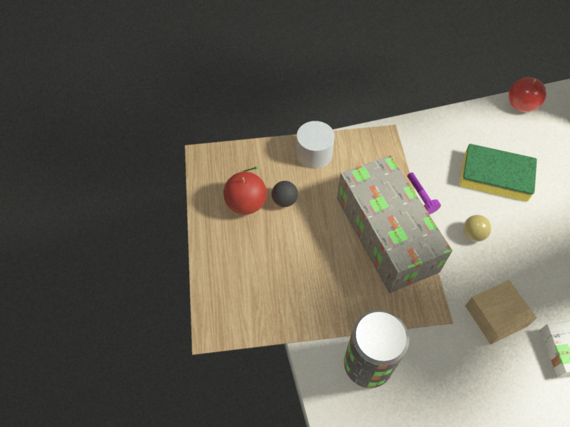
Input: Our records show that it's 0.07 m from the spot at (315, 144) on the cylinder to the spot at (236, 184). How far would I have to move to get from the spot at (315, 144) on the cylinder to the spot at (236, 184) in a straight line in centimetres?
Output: 7 cm
